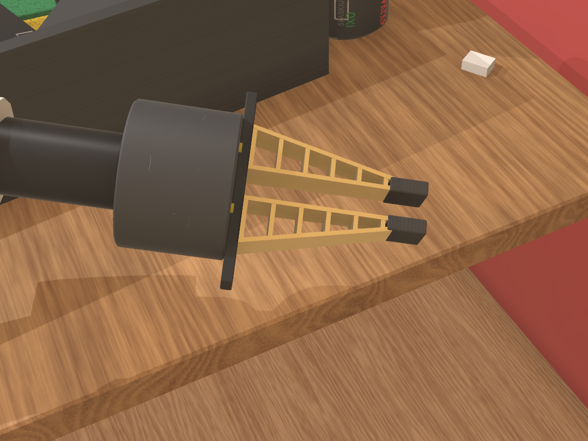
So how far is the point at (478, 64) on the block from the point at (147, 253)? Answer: The distance is about 32.8 cm.
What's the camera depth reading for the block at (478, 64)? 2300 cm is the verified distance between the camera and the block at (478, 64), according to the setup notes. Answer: It looks closer to 70.2 cm, so I'd double-check that 2300 cm.
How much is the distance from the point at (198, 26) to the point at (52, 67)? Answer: Around 11.1 cm.
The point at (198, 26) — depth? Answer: Depth: 61 cm.
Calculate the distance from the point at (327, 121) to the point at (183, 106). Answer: It comes to 26.1 cm.
